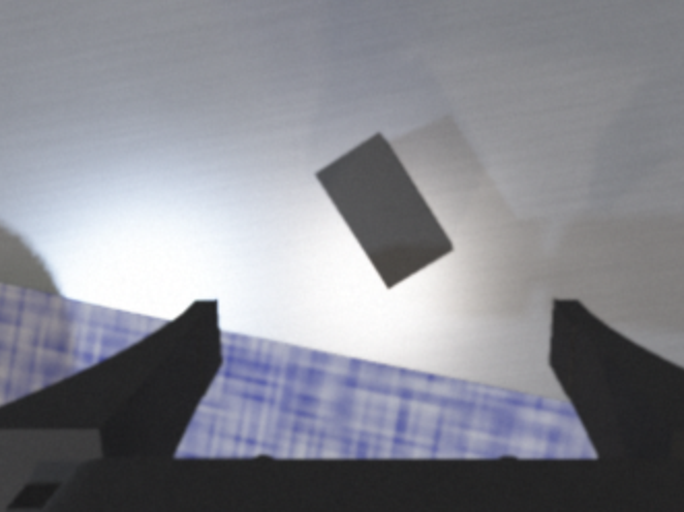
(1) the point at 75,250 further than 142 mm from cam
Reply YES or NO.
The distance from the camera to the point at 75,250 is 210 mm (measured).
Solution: YES
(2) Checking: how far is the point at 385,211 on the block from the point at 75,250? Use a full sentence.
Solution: In the real scene, the point at 385,211 on the block and the point at 75,250 are separated by 115 mm, point to point.
